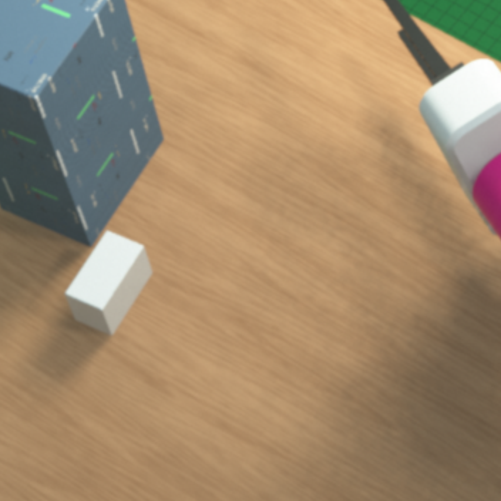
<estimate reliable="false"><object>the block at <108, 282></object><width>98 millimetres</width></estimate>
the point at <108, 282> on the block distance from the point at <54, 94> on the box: 130 millimetres.
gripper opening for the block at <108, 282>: 37 millimetres.
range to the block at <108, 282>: 1077 millimetres.
